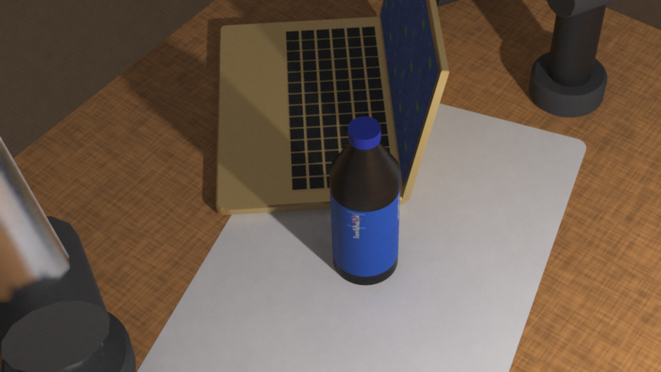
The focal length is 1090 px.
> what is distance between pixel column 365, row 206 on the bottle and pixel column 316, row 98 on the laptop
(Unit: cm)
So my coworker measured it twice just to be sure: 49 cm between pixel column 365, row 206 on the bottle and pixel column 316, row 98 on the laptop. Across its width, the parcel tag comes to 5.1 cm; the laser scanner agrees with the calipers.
Based on your figure, 49 cm.
